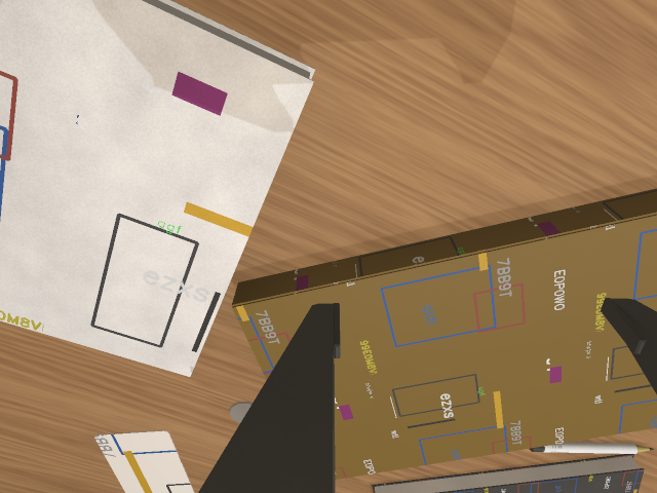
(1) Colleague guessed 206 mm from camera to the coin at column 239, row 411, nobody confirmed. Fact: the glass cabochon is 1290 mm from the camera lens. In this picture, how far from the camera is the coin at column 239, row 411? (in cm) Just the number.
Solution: 30.5
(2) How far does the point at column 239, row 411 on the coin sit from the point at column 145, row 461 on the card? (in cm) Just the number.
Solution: 9.5
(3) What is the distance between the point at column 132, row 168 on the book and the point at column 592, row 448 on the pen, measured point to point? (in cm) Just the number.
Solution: 35
